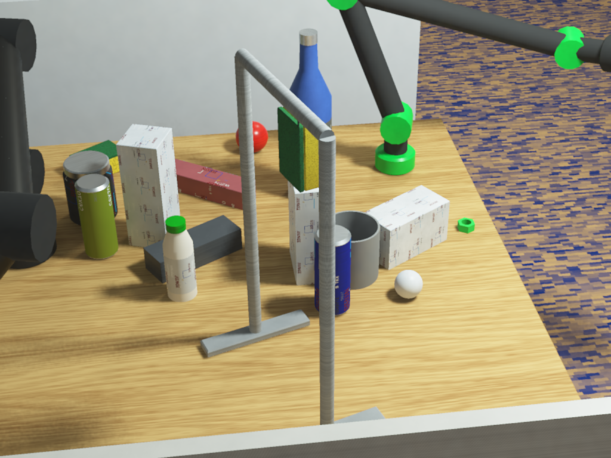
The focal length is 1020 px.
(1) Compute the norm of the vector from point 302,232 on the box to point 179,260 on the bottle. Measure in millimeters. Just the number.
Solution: 188
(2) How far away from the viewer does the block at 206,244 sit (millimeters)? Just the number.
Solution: 1604
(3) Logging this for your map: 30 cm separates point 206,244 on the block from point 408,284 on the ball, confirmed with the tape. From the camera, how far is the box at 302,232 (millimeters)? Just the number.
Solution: 1396
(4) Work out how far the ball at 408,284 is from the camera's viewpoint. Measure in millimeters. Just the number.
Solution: 1394
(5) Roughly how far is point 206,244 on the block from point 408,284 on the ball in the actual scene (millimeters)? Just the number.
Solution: 300
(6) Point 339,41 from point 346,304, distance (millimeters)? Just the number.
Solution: 787
